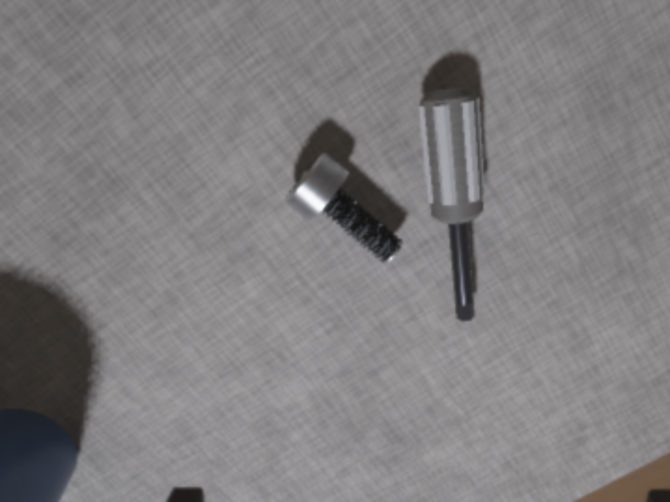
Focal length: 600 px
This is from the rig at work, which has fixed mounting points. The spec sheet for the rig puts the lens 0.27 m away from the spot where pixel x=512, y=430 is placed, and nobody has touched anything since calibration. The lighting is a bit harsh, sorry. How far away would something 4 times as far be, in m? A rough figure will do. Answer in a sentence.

Going by the figure you gave, it's 1.08 m.

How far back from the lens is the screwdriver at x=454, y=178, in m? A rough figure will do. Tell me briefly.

0.22 m.

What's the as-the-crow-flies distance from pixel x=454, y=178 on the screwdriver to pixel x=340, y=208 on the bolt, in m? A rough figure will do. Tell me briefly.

0.04 m

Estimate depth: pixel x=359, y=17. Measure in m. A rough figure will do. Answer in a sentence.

The depth is 0.22 m.

